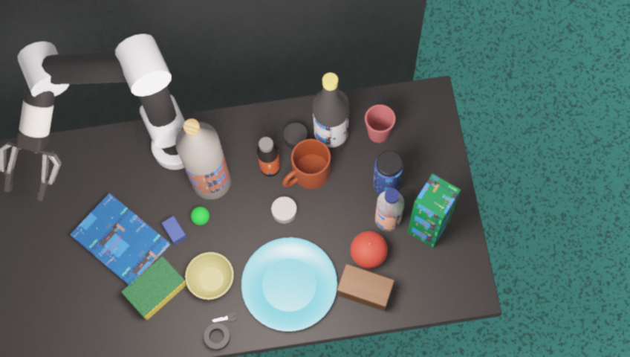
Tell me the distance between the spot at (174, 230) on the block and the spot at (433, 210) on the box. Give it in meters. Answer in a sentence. The segment joining the spot at (174, 230) on the block and the spot at (433, 210) on the box has a length of 0.58 m.
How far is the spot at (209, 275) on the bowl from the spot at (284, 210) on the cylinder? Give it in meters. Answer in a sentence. The segment joining the spot at (209, 275) on the bowl and the spot at (284, 210) on the cylinder has a length of 0.22 m.
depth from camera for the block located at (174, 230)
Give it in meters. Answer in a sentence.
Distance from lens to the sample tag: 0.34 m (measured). The camera is separated from the block located at (174, 230) by 2.06 m.
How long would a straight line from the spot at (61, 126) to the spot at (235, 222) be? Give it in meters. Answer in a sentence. The Euclidean distance from the spot at (61, 126) to the spot at (235, 222) measures 0.95 m.
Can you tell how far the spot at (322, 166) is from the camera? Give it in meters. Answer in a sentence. The z-distance from the camera to the spot at (322, 166) is 2.12 m.
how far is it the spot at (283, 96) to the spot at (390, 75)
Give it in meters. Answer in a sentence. The Euclidean distance from the spot at (283, 96) to the spot at (390, 75) measures 0.33 m.
